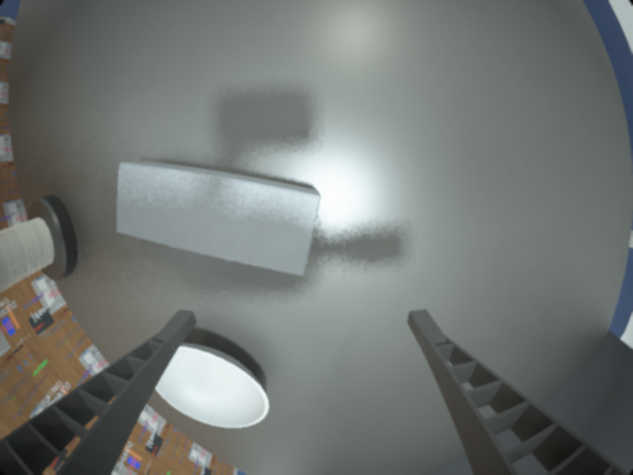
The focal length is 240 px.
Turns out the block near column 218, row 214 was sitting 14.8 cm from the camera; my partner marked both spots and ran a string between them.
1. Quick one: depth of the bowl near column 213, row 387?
Roughly 24.5 cm.
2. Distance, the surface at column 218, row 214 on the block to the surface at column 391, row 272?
Roughly 15.5 cm.
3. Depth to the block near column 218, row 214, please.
14.8 cm.
